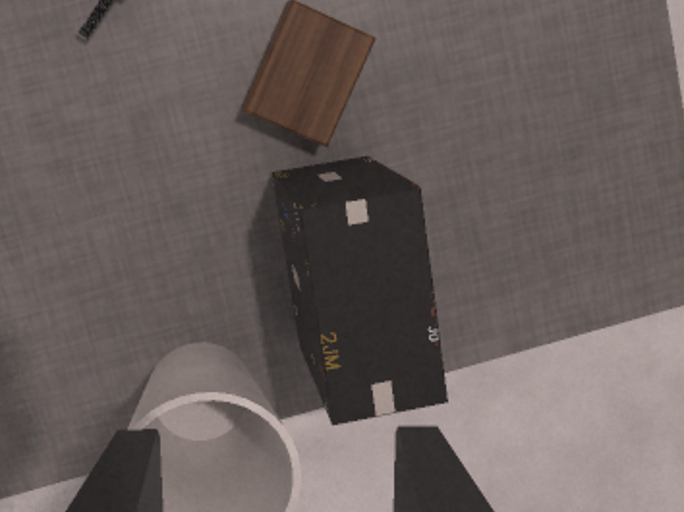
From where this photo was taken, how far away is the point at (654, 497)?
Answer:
45.8 cm
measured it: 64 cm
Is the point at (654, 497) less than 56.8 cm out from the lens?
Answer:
no
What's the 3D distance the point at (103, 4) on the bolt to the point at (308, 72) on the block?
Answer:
12.3 cm
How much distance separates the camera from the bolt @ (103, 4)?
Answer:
48.3 cm
